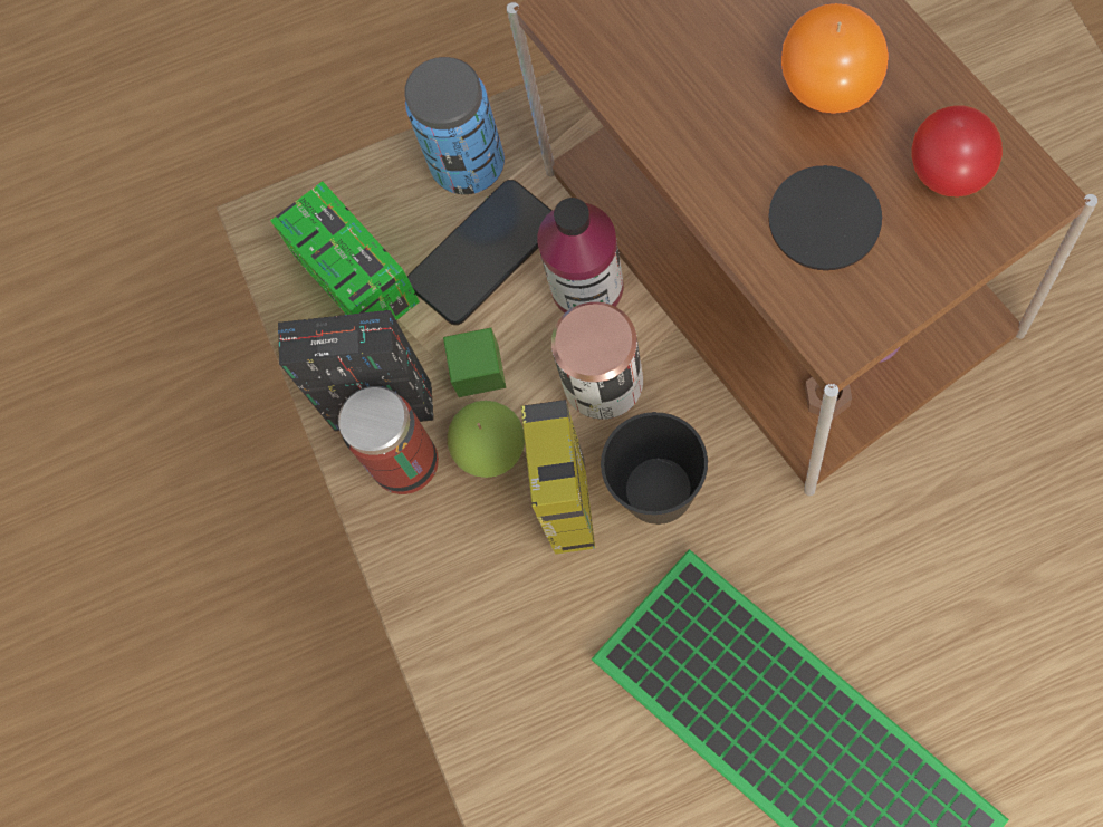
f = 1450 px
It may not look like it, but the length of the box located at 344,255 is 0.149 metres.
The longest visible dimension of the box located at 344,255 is 0.149 metres.
